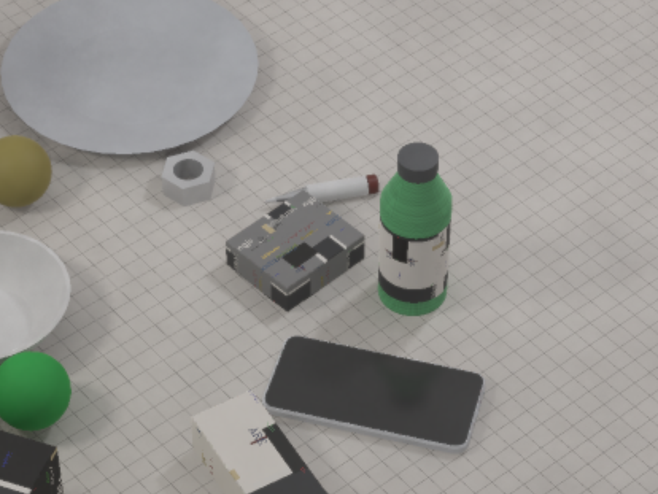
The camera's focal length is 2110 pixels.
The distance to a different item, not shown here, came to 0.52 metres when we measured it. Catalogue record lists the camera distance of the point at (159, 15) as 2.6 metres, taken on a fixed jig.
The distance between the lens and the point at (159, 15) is 2.6 metres.
